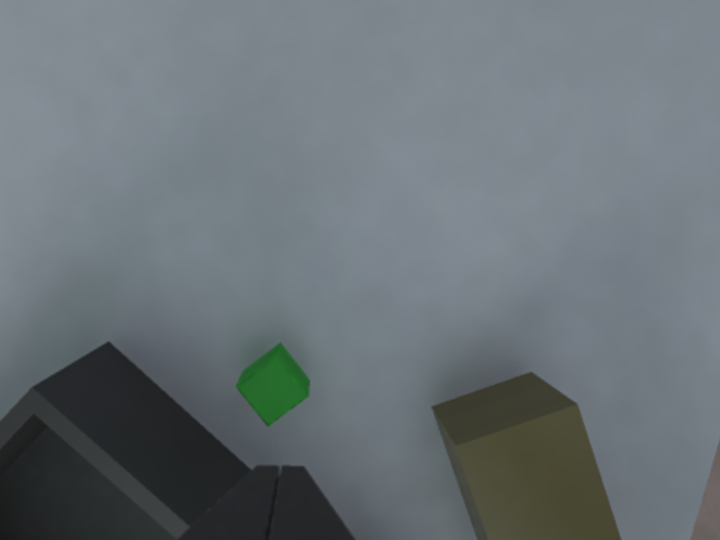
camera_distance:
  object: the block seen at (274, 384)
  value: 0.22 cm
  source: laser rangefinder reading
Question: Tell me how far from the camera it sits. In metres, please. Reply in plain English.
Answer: About 0.22 metres, going by the photo. Is 0.22 cm a typo?

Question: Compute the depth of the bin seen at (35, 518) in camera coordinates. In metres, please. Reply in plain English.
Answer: The bin seen at (35, 518) sits about 0.23 metres away.

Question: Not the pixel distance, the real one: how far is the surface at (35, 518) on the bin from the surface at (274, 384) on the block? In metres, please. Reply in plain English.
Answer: About 0.15 metres, straight-line.

